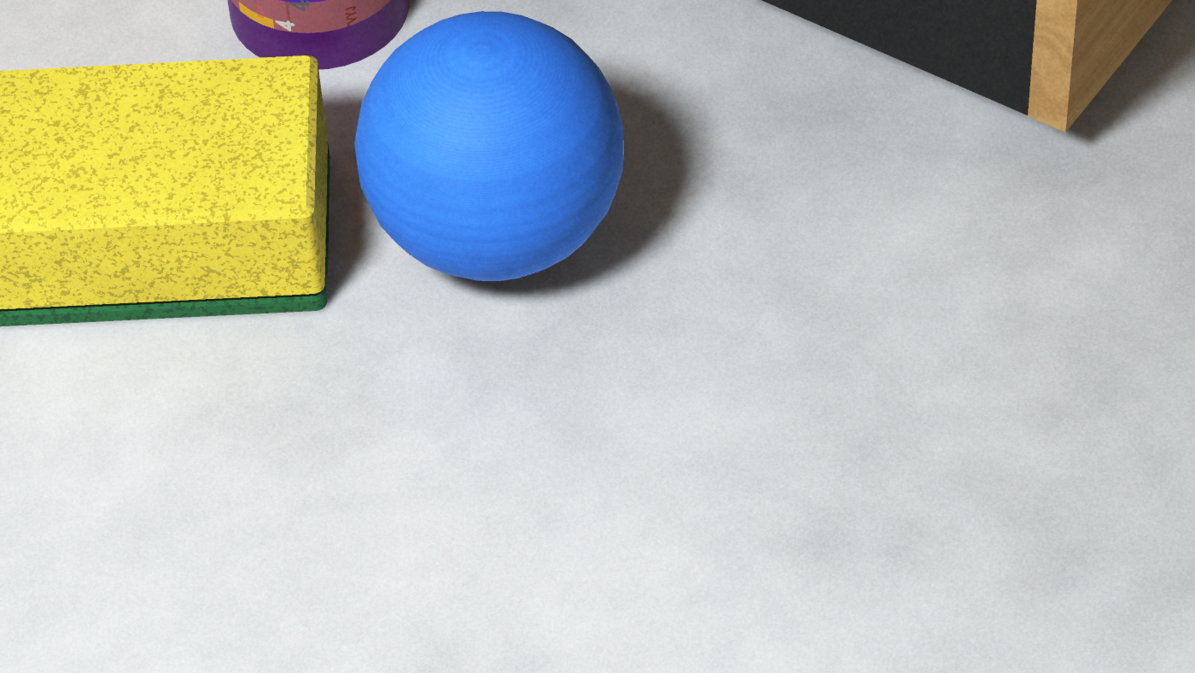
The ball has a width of 7 centimetres.
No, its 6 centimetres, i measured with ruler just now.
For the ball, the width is 6 centimetres.
